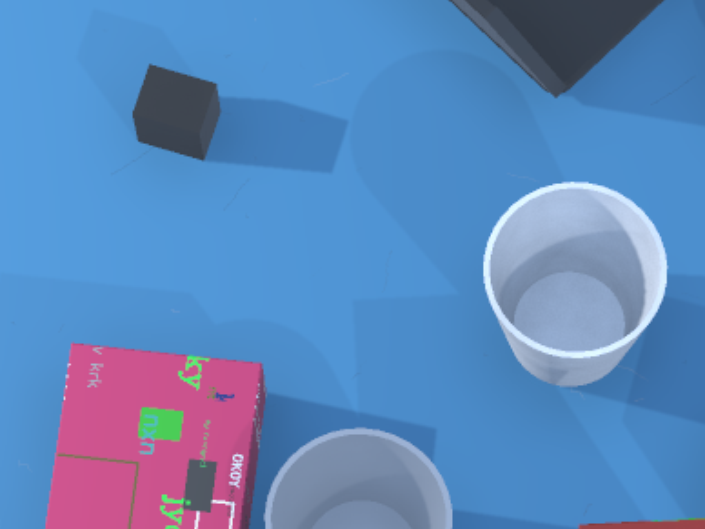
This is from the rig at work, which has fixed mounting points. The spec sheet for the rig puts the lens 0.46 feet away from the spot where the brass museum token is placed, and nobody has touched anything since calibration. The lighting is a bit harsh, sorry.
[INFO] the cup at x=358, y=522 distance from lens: 7 feet
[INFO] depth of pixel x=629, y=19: 7 feet
